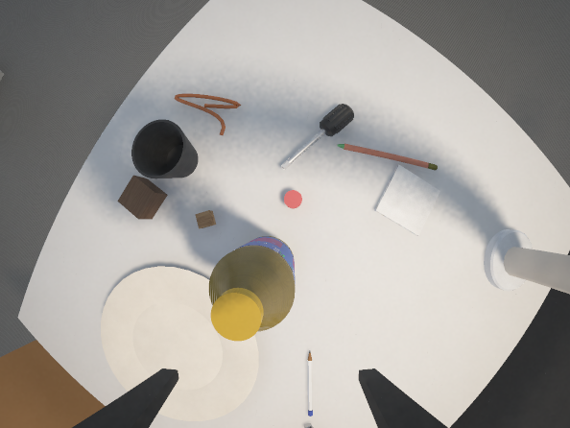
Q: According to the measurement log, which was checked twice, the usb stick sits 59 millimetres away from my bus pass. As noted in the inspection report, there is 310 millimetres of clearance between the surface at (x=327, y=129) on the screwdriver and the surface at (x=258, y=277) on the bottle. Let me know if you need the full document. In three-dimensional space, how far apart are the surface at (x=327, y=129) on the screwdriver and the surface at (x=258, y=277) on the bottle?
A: 310 millimetres.
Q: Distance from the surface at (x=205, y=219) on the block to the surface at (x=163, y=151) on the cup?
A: 147 millimetres.
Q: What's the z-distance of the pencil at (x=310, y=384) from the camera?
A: 516 millimetres.
